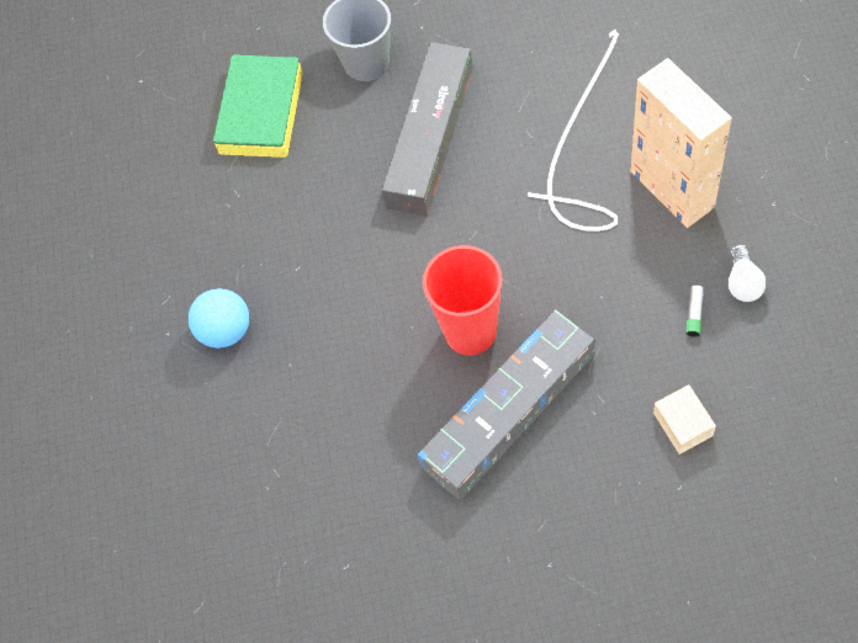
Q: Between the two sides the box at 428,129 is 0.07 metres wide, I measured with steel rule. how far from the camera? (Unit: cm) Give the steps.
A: Physical size: about 7.0 cm (given)
Edge pixels: (404, 121), (451, 135)
Size in the image = sqrt((451 - 404)^2 + (135 - 121)^2) = 49 px
Focal length: about 1320 px
Distance = focal length * physical size / size in the image = 1320 * 7.0 / 49 = 188.6 cm
